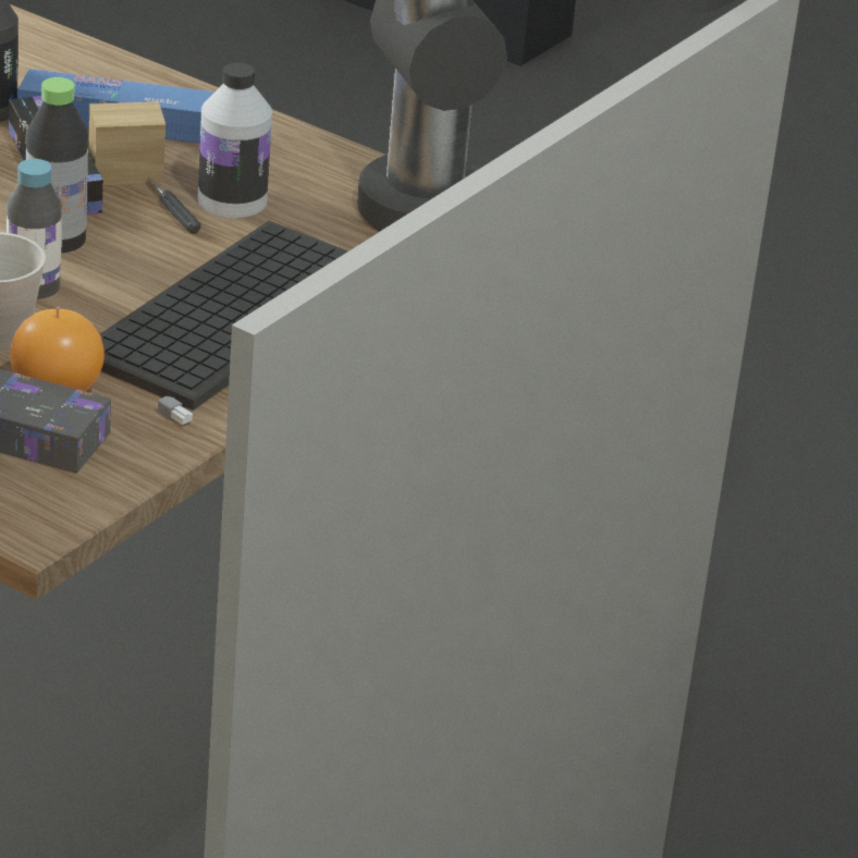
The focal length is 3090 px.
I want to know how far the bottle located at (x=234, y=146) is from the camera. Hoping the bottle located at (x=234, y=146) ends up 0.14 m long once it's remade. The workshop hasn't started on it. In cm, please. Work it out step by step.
Real size ≈ 15.0 cm
Opposite edges: (231, 217), (239, 64)
Size in the image = √((239 − 231)² + (217 − 64)²) = 153 px
Distance from the camera = focal length × real size / size in the image = 3090 × 15.0 / 153 = 302.9 cm
